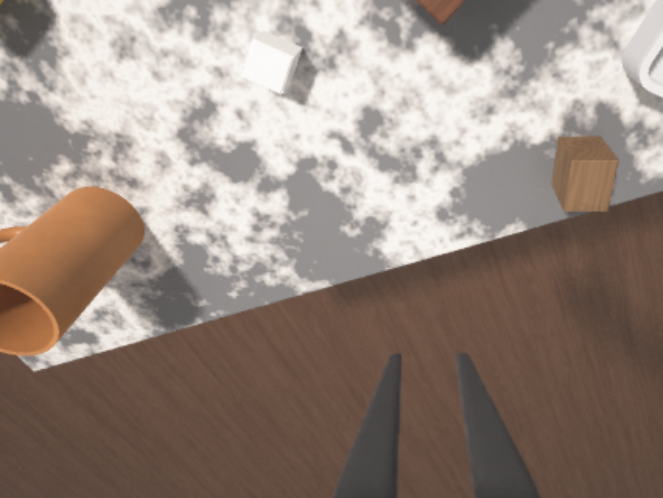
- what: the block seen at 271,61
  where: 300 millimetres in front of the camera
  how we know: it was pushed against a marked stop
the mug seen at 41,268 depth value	341 millimetres.
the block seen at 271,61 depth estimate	300 millimetres.
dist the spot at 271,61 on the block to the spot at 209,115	79 millimetres.
